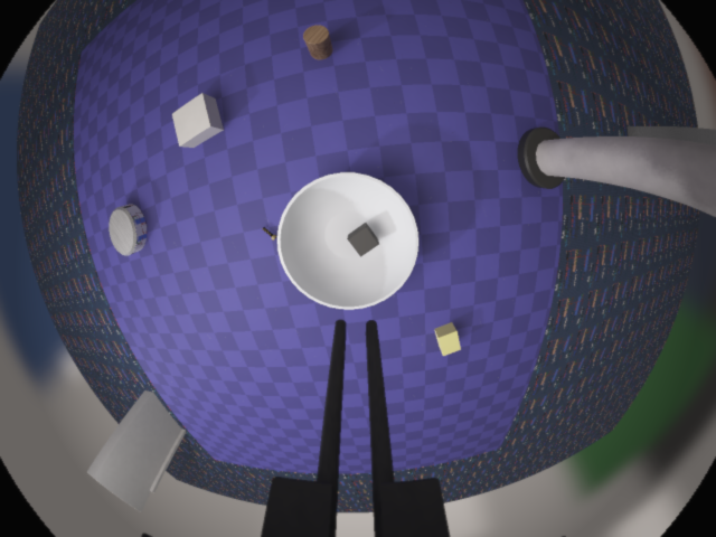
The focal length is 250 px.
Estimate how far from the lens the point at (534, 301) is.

Around 35.3 centimetres

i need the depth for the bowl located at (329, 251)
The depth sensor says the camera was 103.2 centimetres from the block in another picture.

Around 32.4 centimetres

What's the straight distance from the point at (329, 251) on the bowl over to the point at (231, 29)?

Around 37.2 centimetres

